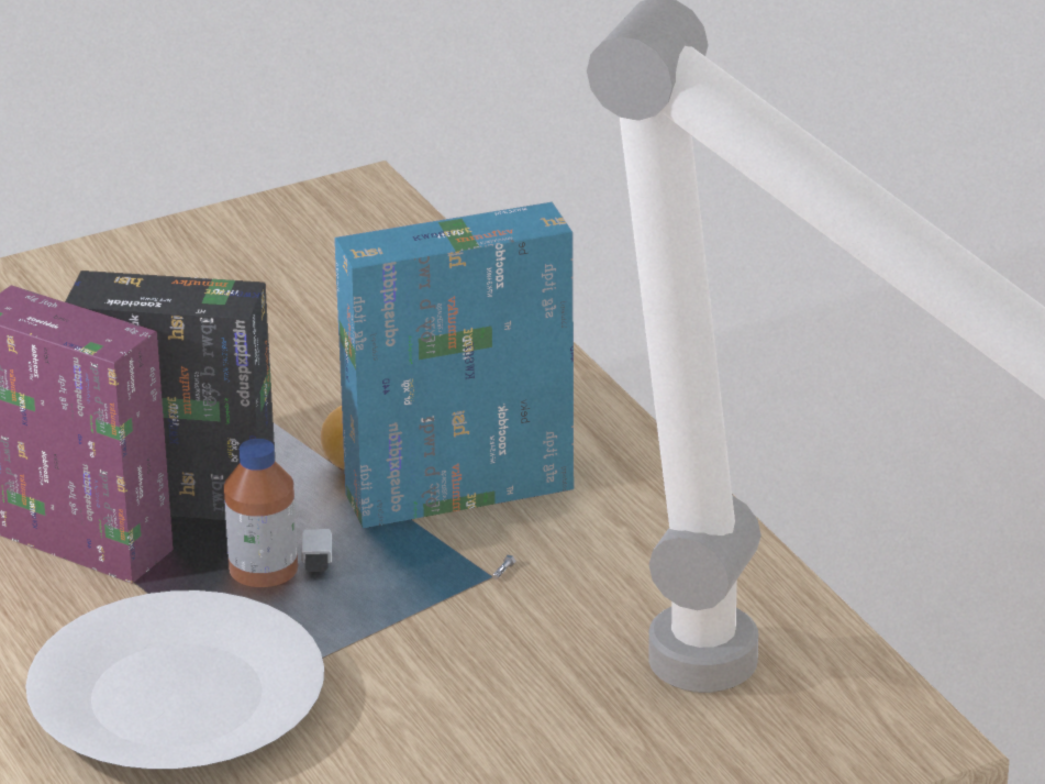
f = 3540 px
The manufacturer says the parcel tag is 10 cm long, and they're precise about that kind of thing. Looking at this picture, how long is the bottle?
Probably 13 cm.
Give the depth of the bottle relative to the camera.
Around 303 cm.
